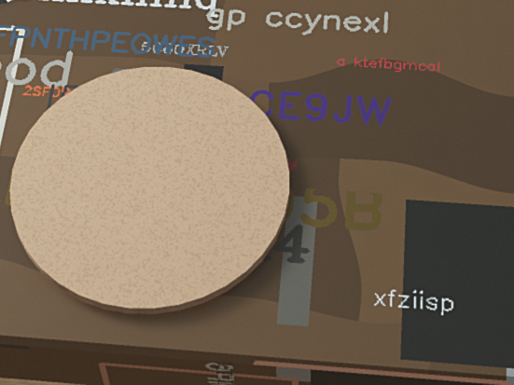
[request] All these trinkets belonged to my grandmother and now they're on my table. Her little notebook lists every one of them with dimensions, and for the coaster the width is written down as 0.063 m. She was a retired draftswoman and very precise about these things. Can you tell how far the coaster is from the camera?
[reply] about 0.333 m
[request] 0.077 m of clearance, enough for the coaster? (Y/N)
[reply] Y
